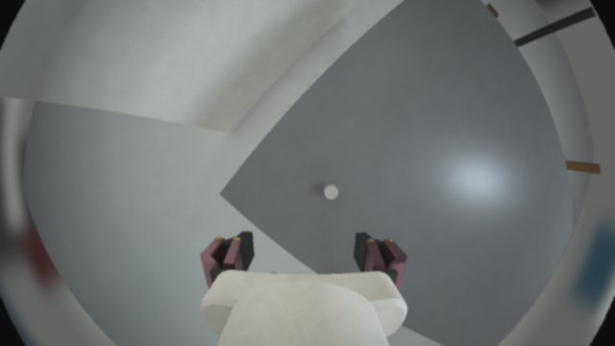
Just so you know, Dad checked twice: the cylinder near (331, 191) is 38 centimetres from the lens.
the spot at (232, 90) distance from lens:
70.1 centimetres
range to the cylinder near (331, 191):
38 centimetres
